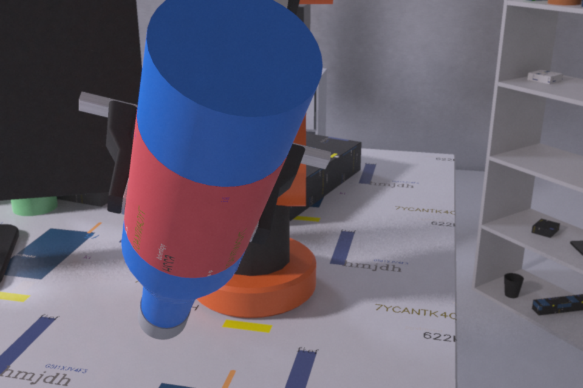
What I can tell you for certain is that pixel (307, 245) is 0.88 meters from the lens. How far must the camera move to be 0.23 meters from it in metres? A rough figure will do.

0.65

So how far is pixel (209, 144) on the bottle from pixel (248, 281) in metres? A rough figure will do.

0.5

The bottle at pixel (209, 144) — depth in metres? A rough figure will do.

0.23

